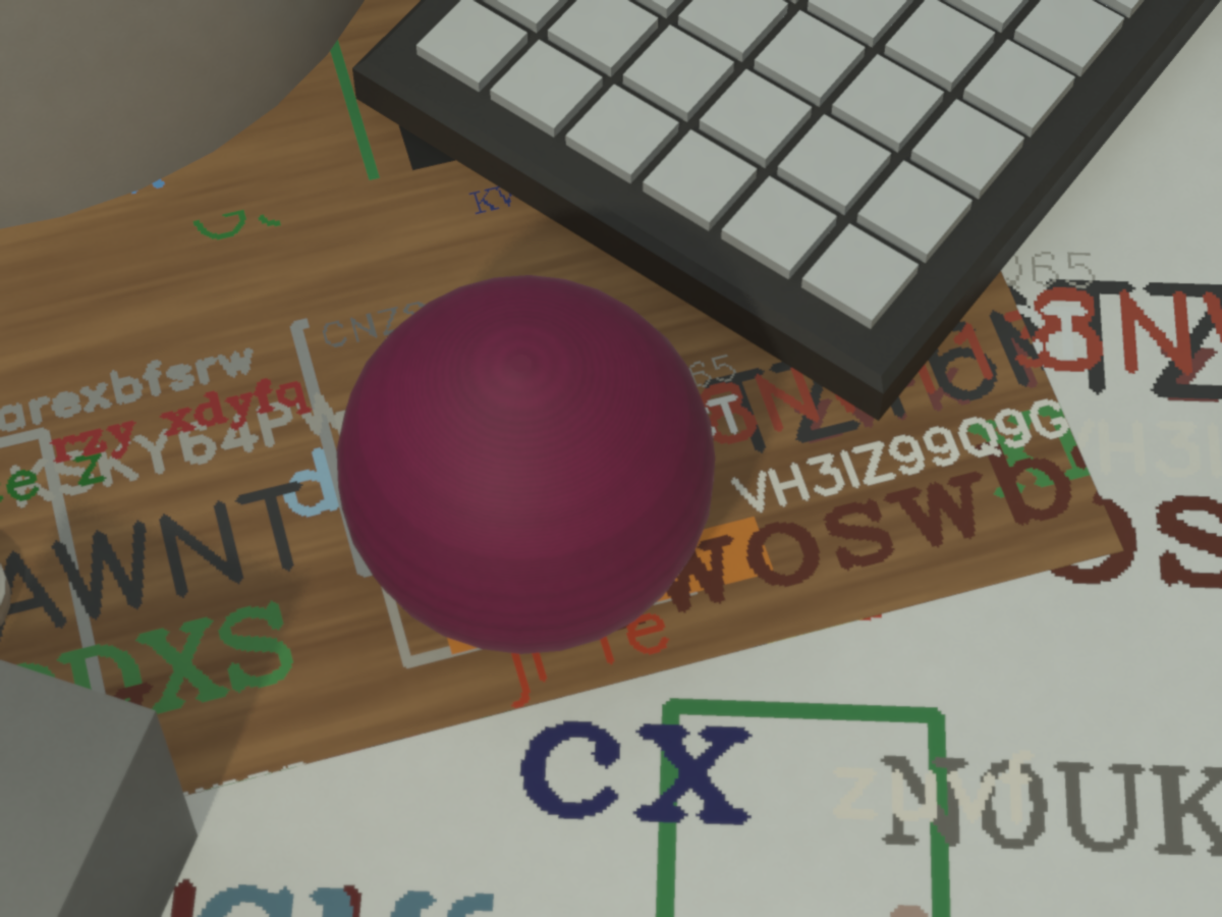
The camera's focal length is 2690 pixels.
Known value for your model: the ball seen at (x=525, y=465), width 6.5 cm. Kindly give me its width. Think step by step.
Physical span = 6.5 cm, as given
Answer: 6.5 cm
